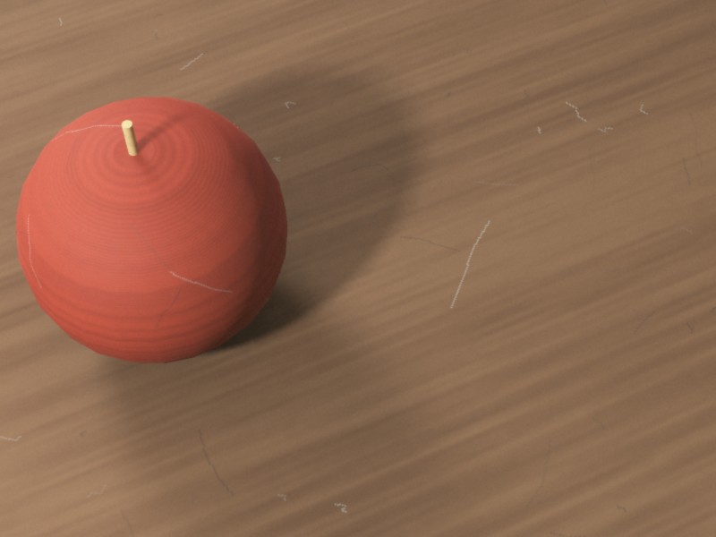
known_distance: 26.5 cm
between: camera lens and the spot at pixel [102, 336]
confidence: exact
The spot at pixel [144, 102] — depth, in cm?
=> The spot at pixel [144, 102] has a depth from the camera of 27.2 cm.
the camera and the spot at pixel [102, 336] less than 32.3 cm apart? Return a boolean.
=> true
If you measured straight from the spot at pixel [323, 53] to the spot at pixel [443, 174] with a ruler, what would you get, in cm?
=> The vector from the spot at pixel [323, 53] to the spot at pixel [443, 174] has a length of 4.7 cm.
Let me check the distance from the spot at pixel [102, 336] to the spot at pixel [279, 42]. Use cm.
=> Straight-line distance, the spot at pixel [102, 336] to the spot at pixel [279, 42]: 10.7 cm.
